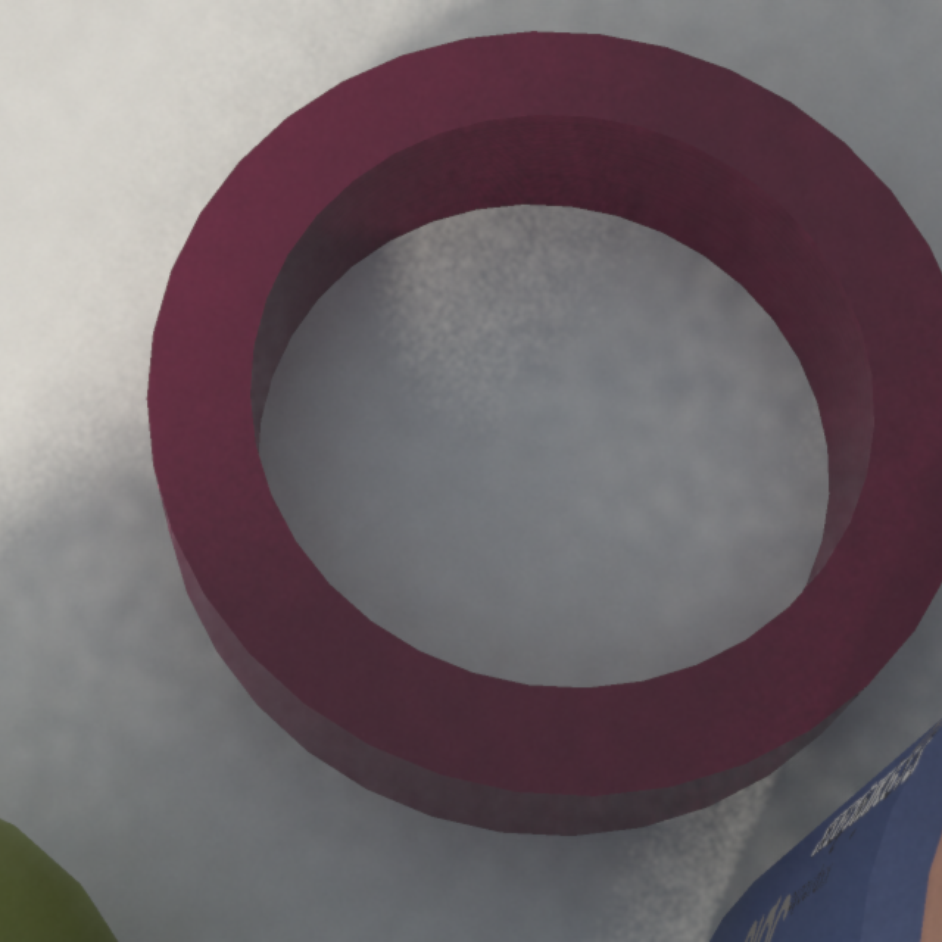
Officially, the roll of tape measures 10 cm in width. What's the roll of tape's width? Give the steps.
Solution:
Physical size = 10.0 cm (given)
So the width is 10.0 cm.
